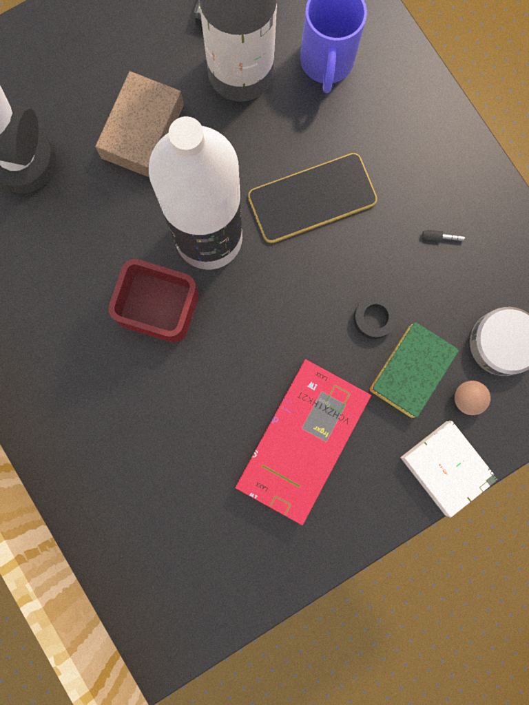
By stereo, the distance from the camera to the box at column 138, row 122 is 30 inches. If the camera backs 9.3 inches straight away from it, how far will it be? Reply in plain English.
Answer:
Going by the figure you gave, it's 39.3 inches.
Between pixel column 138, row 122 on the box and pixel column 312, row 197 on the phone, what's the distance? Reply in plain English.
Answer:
8.2 inches
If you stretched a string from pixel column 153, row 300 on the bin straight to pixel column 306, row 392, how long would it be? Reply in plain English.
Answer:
7.8 inches
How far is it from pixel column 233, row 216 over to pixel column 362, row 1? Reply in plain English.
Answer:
11.2 inches
